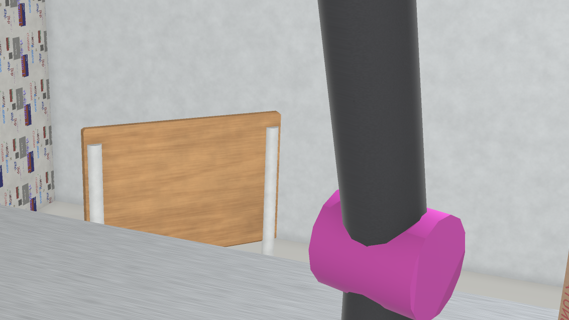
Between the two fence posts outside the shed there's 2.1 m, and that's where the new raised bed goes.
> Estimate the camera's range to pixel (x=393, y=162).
Close to 0.389 m.
